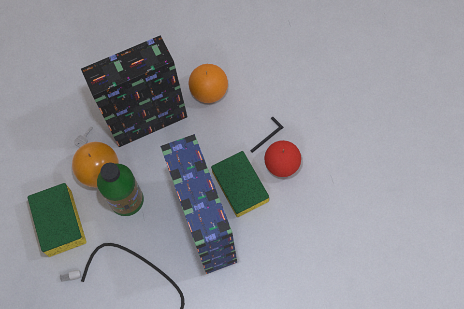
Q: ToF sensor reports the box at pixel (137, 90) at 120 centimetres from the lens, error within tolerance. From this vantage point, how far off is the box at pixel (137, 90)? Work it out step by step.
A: Distance from the camera = 120.0 cm (given)
Answer: 120.0 cm
